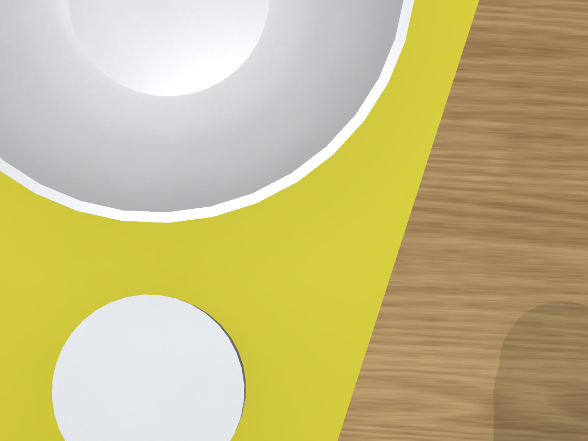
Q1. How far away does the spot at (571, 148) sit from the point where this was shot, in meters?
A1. 0.952

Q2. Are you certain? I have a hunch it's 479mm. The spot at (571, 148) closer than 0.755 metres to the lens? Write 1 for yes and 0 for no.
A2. 0

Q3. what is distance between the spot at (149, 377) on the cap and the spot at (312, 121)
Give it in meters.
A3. 0.09

